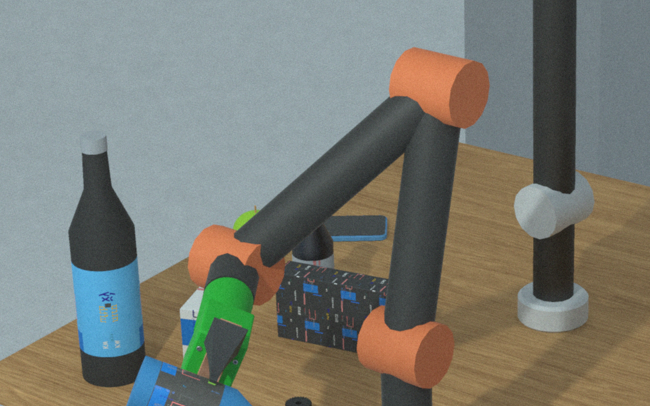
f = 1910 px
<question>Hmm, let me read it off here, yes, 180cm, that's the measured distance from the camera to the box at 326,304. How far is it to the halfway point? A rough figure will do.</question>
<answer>90cm.</answer>
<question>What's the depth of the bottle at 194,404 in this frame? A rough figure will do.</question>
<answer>About 131cm.</answer>
